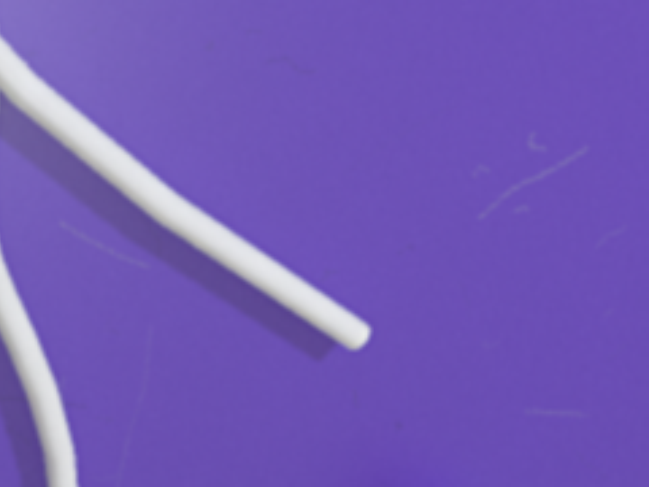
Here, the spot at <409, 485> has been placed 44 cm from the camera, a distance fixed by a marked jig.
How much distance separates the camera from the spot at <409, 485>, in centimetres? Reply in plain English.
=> 44 cm from the camera.
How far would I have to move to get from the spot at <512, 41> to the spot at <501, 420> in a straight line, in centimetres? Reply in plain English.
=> Straight line: 14.2 cm.
